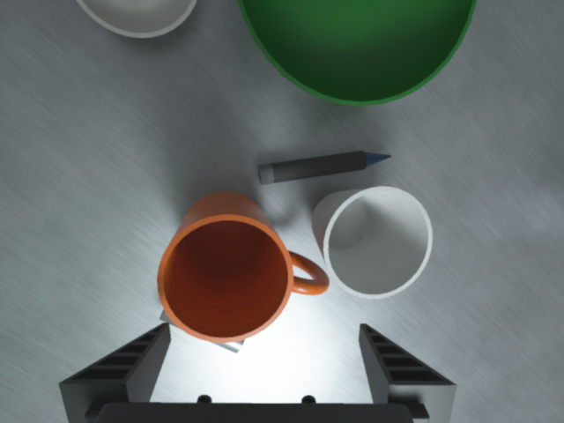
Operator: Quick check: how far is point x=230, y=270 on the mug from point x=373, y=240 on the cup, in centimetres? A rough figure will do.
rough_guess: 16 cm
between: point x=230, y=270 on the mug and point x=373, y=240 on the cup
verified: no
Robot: 12 cm
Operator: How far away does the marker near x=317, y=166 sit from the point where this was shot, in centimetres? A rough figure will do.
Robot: 27 cm
